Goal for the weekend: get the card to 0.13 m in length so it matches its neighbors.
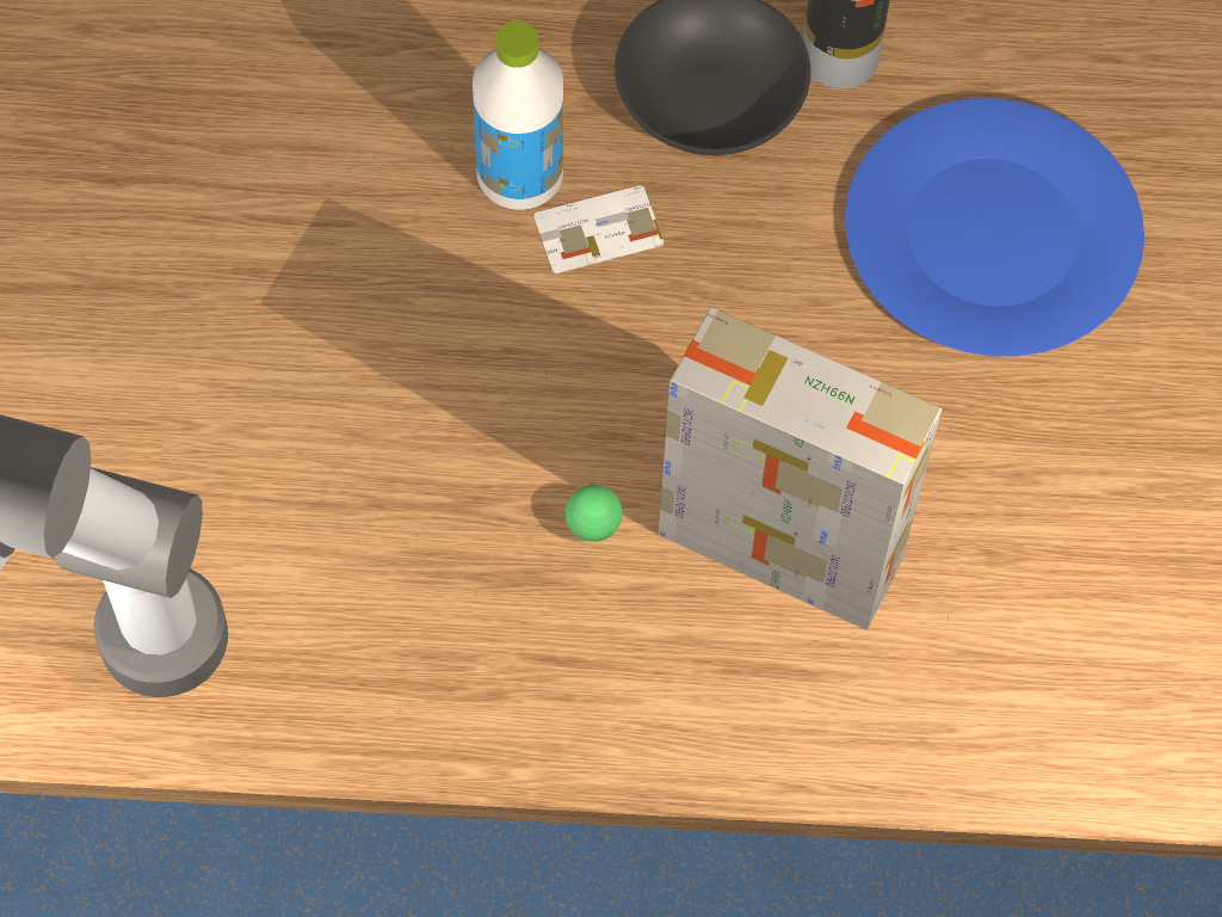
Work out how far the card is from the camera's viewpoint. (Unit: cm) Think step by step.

Real size ≈ 8.5 cm
Edge pixels: (543, 243), (653, 214)
Apparent size = √((653 − 543)² + (243 − 214)²) = 114 px
Focal length ≈ 2870 px
Depth = focal length × real size ÷ apparent size = 2870 × 8.5 ÷ 114 = 214.0 cm
